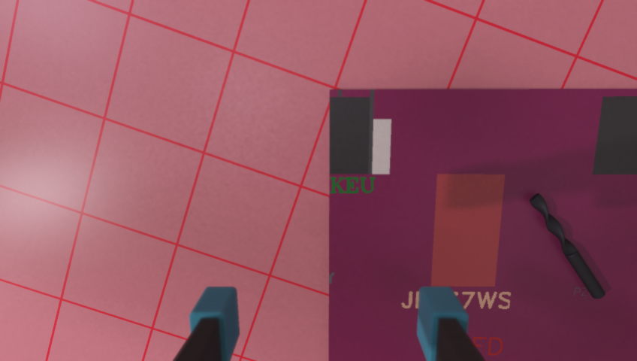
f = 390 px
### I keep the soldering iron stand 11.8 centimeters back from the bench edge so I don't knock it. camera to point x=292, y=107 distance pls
19.8 centimeters.

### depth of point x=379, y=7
18.8 centimeters.

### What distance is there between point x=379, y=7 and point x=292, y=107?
6.4 centimeters.

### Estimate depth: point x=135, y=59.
19.4 centimeters.

